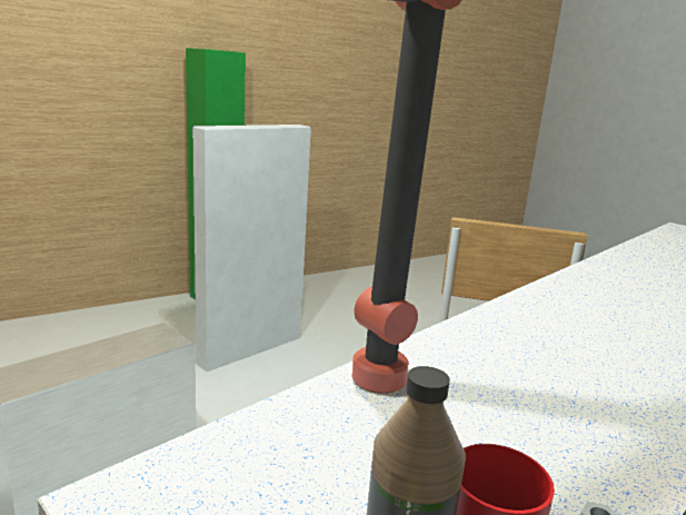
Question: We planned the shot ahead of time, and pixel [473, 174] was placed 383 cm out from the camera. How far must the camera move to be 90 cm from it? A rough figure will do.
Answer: 293 cm.

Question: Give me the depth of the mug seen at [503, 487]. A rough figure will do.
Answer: 49 cm.

